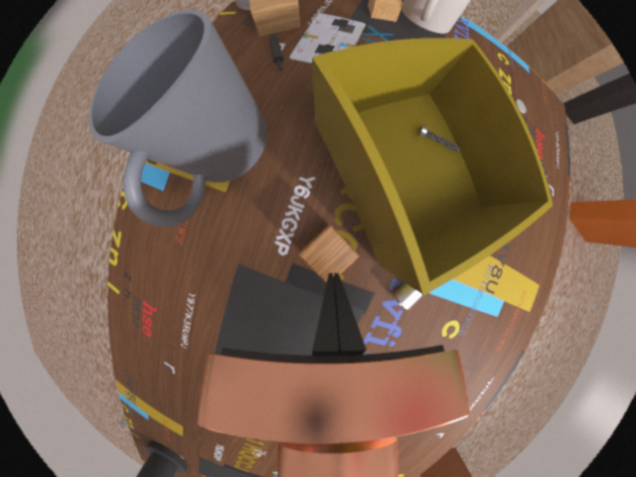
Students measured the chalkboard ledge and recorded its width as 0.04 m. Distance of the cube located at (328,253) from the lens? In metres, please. 0.141
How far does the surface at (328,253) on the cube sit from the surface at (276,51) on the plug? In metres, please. 0.189
